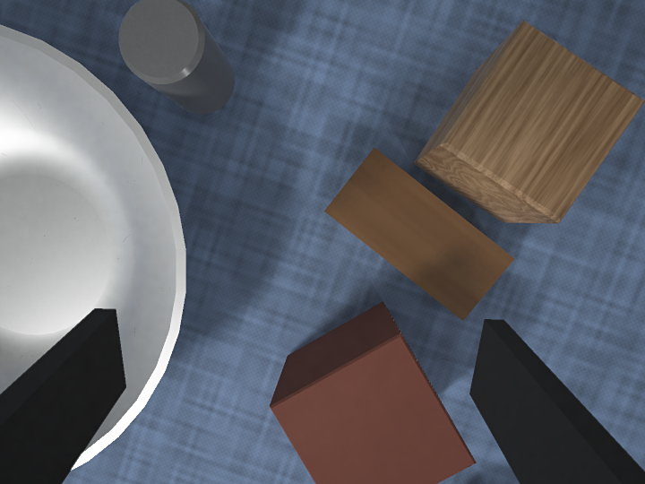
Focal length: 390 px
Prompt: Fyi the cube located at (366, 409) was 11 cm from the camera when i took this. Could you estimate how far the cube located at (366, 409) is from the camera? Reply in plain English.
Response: No need to estimate: it's 11 cm.

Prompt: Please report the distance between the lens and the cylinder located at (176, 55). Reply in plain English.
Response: 11 cm.

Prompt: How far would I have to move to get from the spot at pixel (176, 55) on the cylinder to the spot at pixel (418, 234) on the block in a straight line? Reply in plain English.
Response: I get 9 cm.

